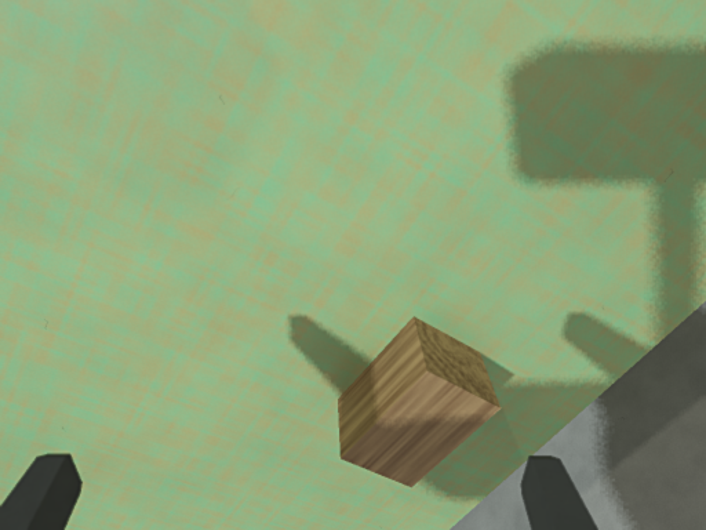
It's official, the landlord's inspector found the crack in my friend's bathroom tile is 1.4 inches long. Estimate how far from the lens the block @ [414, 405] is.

8.5 inches.

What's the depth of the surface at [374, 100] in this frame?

7.2 inches.

